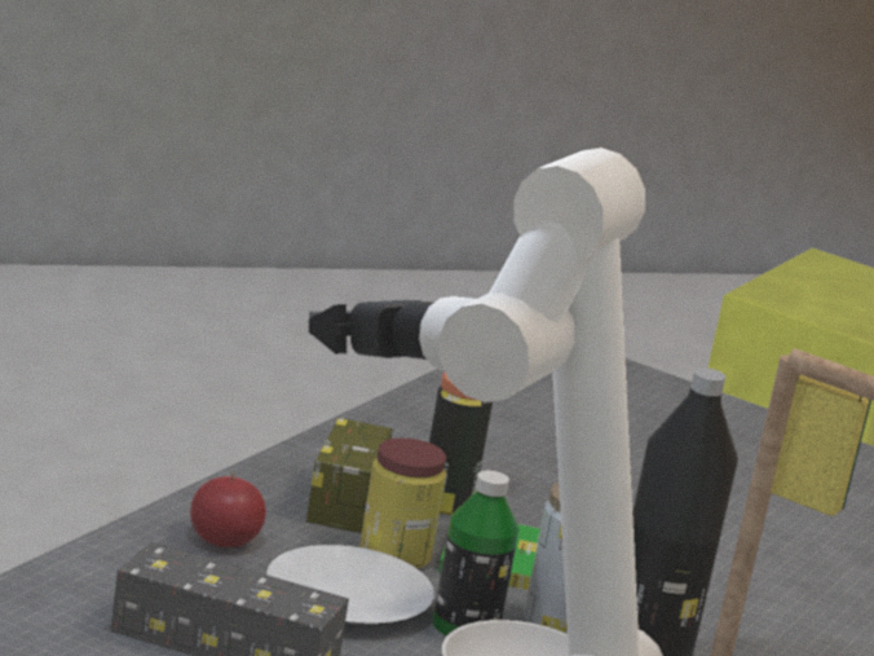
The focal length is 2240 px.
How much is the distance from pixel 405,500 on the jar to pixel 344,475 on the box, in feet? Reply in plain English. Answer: Pixel 405,500 on the jar and pixel 344,475 on the box are 0.4 feet apart.
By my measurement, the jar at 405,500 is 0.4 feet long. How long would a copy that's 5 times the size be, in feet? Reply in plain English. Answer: That would be 2 feet.
